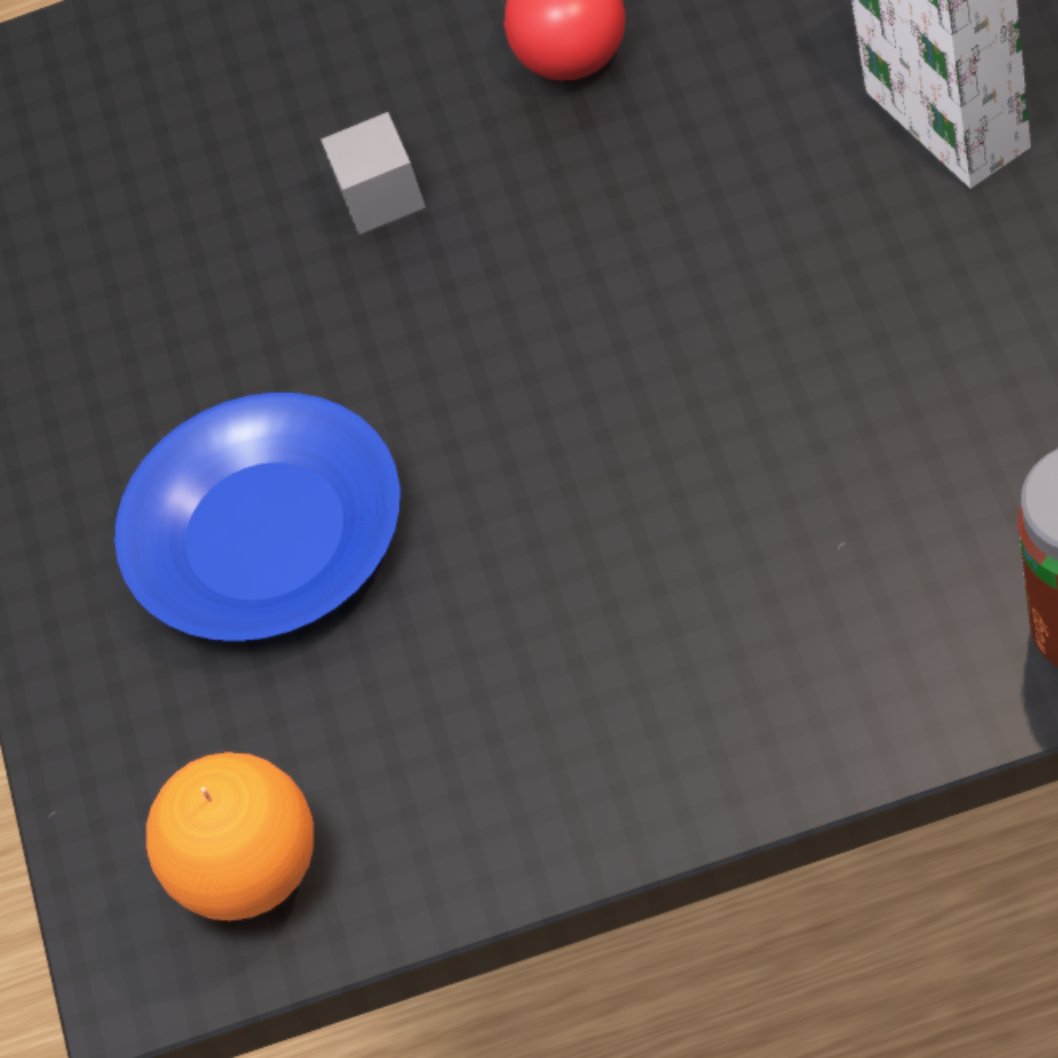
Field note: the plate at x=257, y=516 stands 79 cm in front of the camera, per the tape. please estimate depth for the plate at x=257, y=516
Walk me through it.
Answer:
Depth ≈ 79.0 cm (from the question)
There's nothing to calculate: the depth is 79.0 cm.
